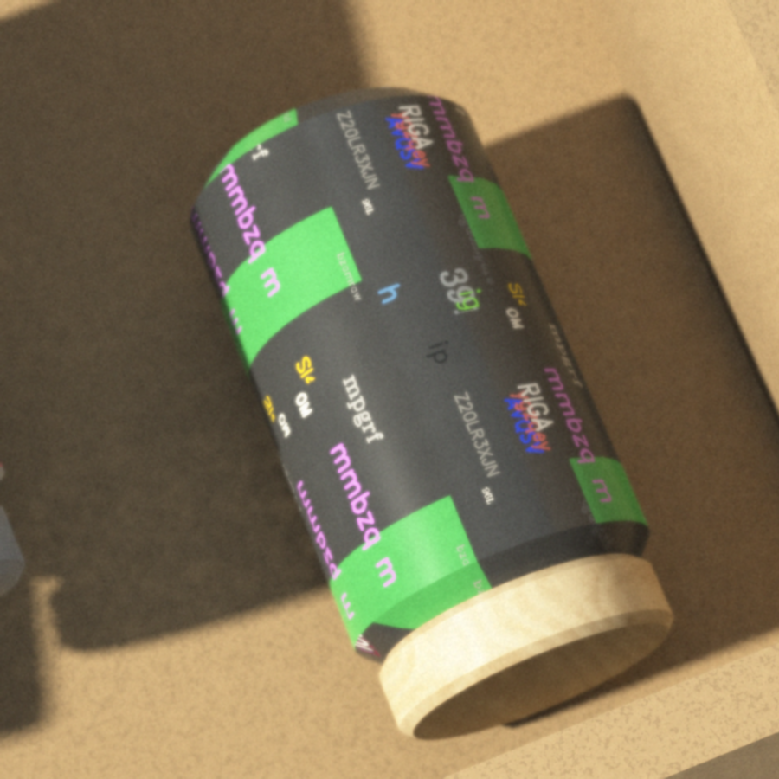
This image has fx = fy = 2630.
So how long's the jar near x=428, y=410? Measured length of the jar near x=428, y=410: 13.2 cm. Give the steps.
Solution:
Actual size ≈ 13.2 cm (as stated)
So the length is 13.2 cm.
